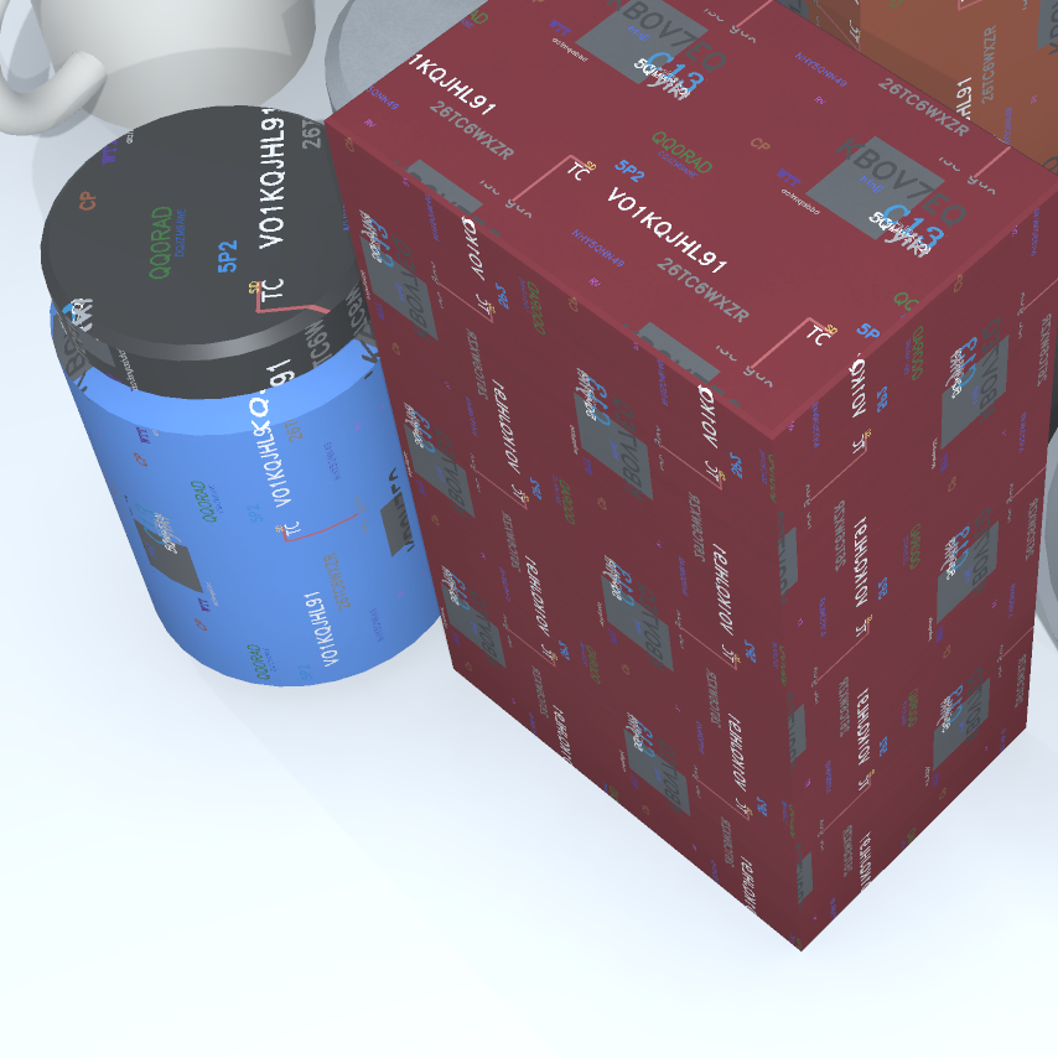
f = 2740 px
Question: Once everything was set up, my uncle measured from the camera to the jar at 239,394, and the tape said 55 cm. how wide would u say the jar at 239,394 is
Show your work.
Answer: Distance from the camera ≈ 55.0 cm (given)
Edge pixels: (88, 436), (381, 367)
Size in the image = √((381 - 88)² + (436 - 367)²) = 301 px
Actual size = distance from the camera · size in the image / focal length = 55.0 · 301 / 2740 = 6.0 cm
